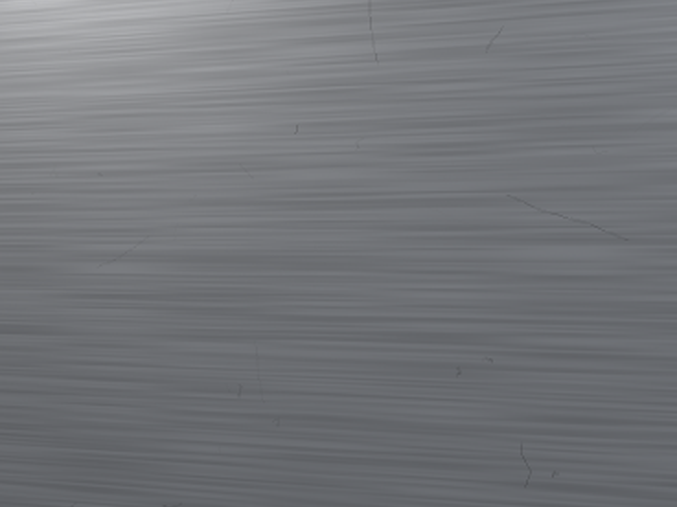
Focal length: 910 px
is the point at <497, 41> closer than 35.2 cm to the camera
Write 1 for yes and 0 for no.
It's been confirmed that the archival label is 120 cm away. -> 1
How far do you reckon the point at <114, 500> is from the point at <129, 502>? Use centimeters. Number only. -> 0.5
